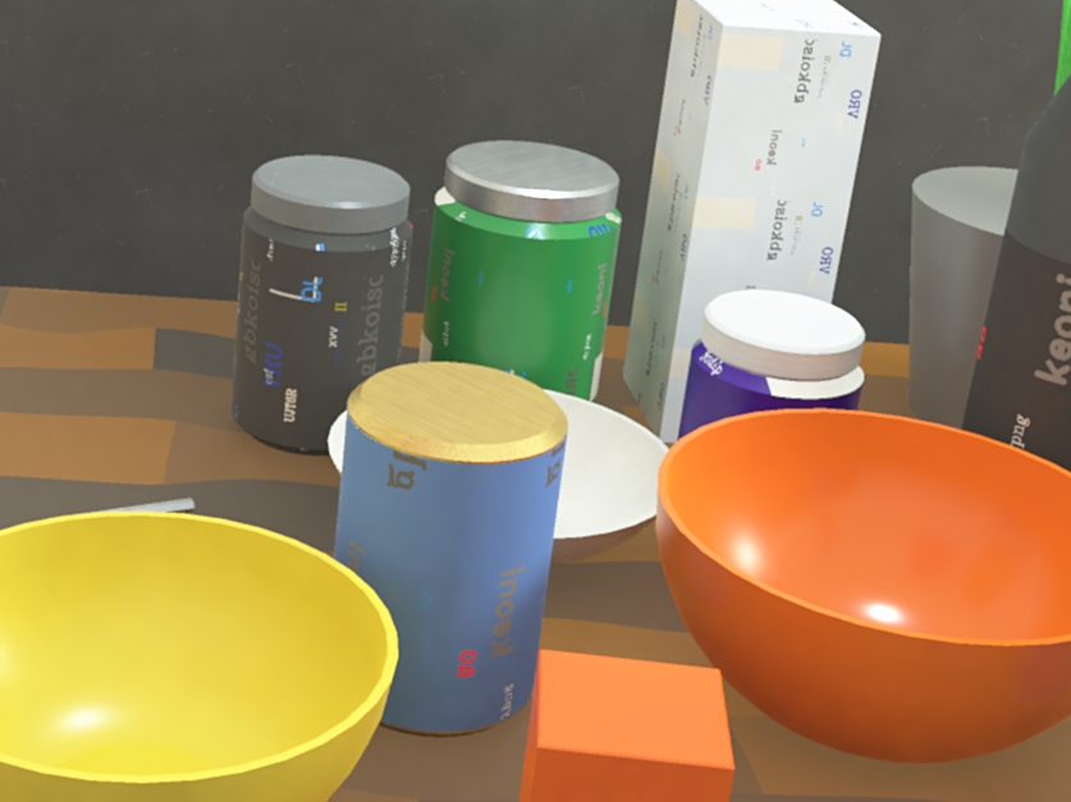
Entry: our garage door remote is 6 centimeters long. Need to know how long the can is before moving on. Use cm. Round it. 13
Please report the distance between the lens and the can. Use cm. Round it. 62
